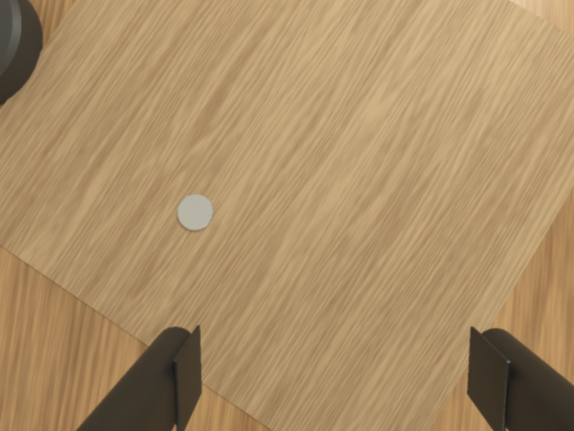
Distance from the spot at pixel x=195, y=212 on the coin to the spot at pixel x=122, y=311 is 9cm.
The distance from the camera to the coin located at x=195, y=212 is 28.5cm.
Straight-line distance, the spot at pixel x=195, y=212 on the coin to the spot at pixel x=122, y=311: 9cm.
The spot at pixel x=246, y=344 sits 27.8cm from the camera.
